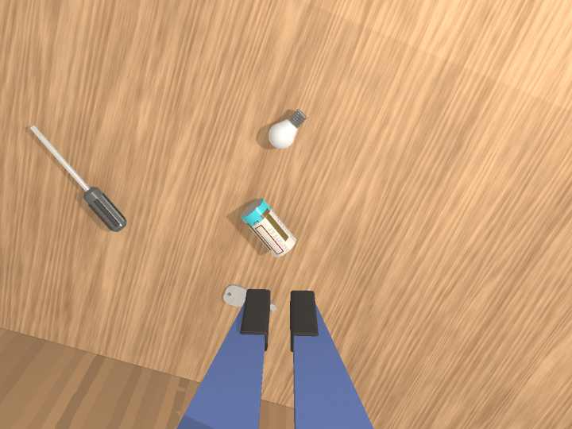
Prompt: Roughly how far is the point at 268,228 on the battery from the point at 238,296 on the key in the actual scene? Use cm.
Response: 9.3 centimetres

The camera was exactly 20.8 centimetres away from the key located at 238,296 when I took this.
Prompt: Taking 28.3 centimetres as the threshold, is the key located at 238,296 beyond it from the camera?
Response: no

